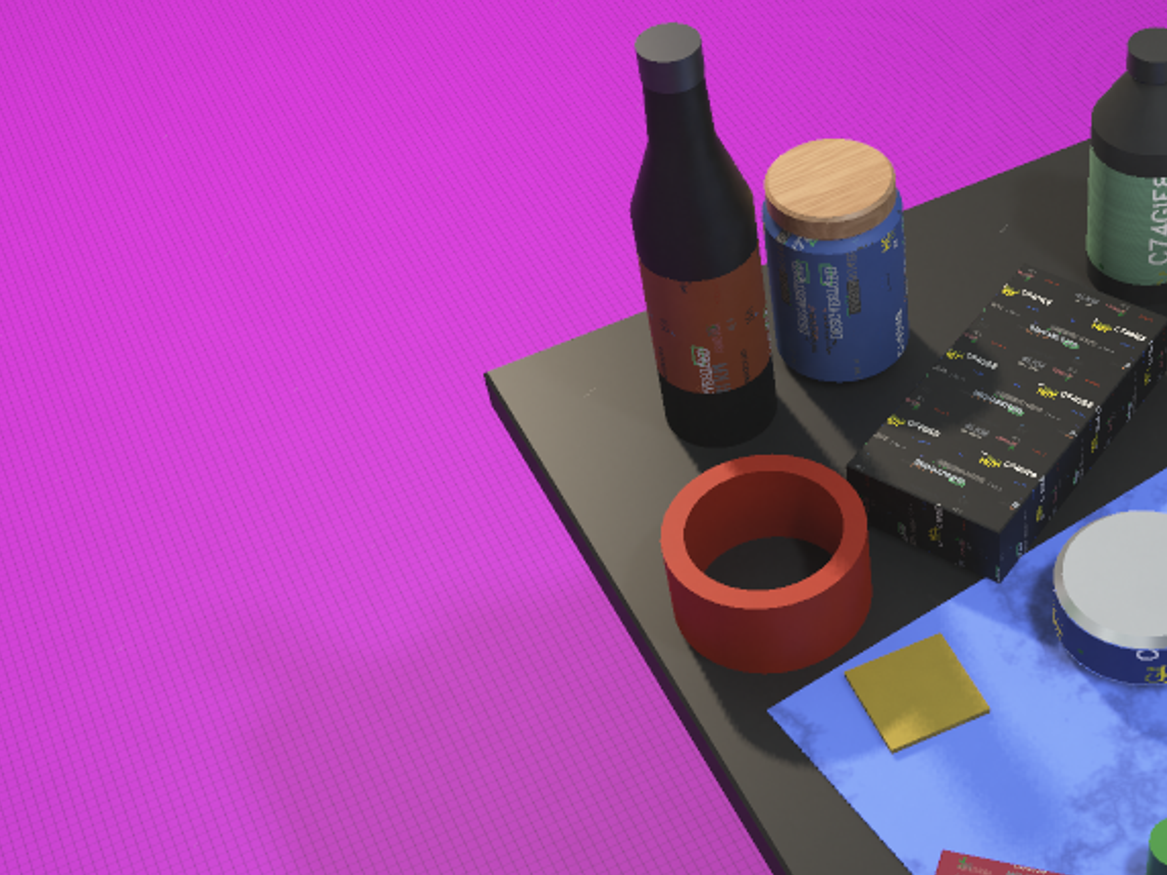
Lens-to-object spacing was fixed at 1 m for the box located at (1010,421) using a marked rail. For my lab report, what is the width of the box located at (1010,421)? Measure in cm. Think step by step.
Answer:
Distance = 100.0 cm (as stated)
Endpoints: (939, 359), (1084, 472)
Size in the image = sqrt((1084 - 939)^2 + (472 - 359)^2) = 184 px
Focal length ≈ 2080 px
Physical size = distance * size in the image / focal length = 100.0 * 184 / 2080 = 8.8 cm
